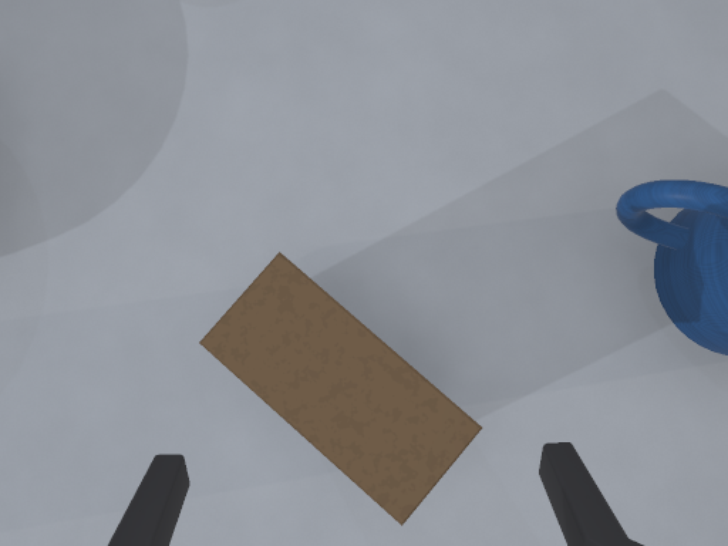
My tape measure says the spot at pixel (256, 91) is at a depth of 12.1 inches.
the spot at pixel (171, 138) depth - 12 inches
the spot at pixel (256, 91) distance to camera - 12.1 inches
